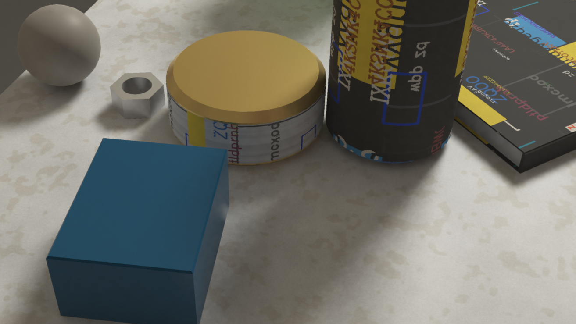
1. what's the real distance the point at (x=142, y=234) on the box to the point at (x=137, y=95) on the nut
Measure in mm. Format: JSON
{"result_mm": 132}
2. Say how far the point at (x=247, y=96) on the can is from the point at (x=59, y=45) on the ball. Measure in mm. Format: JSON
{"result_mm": 113}
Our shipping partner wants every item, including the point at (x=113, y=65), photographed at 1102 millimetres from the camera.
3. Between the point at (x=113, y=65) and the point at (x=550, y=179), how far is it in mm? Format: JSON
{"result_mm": 260}
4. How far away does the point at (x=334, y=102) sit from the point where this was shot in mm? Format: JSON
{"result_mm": 405}
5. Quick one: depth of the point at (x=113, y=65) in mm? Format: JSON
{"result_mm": 476}
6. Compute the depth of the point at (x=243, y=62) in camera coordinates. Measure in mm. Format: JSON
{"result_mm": 419}
